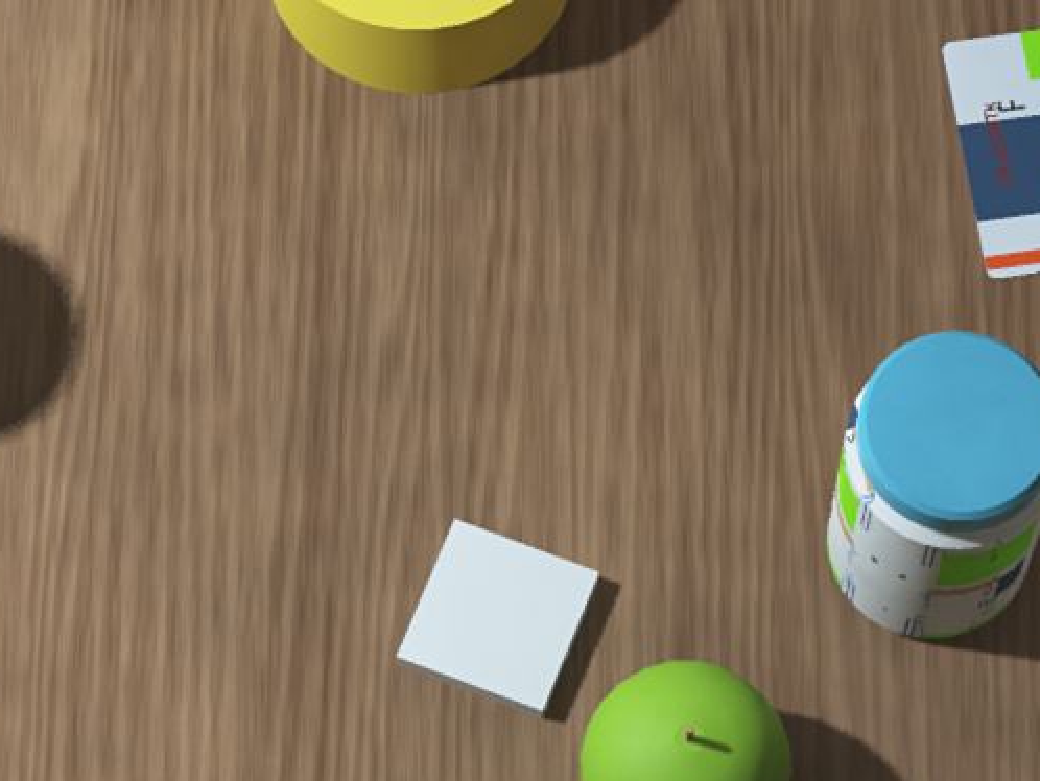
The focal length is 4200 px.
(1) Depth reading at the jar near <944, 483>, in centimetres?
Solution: 123 cm
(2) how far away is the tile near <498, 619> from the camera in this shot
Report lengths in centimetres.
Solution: 132 cm
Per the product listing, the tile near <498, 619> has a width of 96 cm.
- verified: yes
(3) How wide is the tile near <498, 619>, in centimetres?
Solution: That 96 cm doesn't fit this picture. I'd estimate 5 cm.
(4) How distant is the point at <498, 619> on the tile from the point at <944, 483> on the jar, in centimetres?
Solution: 17 cm
